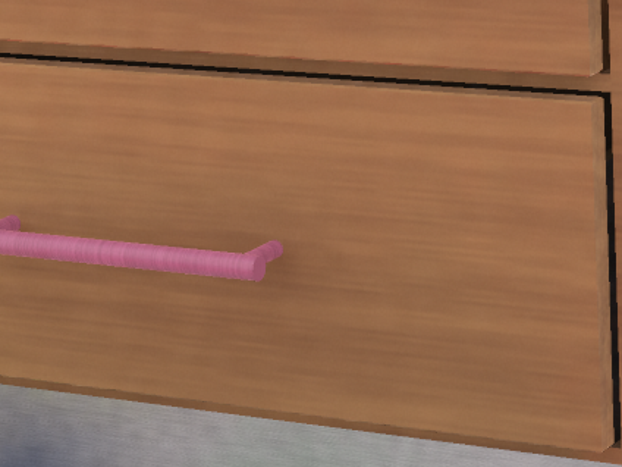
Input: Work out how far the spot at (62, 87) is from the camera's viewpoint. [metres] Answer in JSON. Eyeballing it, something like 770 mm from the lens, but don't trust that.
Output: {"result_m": 1.36}
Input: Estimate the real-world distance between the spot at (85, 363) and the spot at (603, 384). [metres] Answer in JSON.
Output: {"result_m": 0.26}
